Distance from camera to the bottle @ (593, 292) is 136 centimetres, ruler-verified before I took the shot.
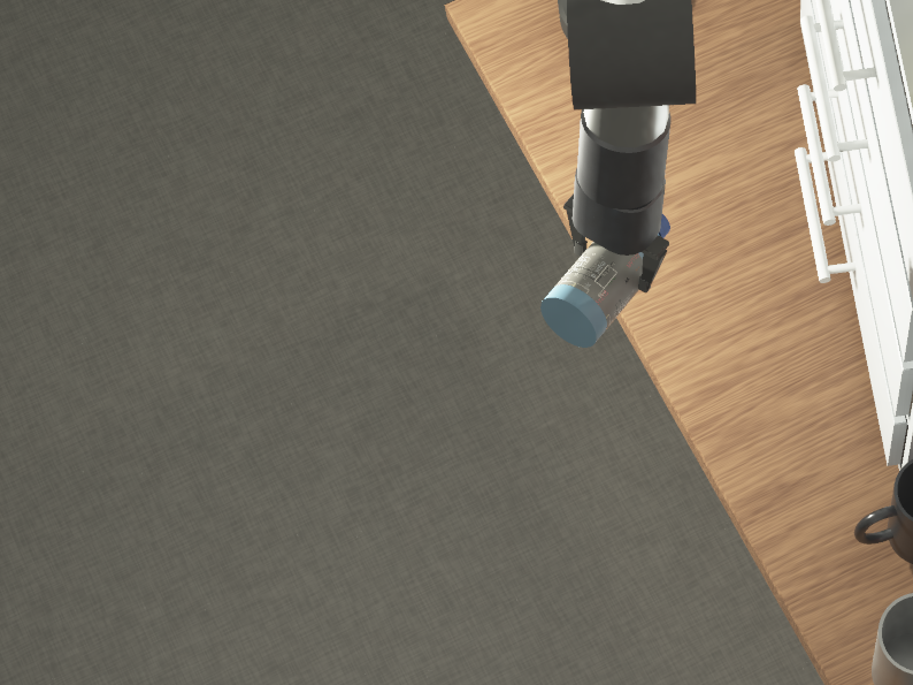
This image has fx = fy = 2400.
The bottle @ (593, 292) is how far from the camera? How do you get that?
Distance from the camera = 136.0 cm (from the question)
No estimate is needed, so the answer is 136.0 cm.
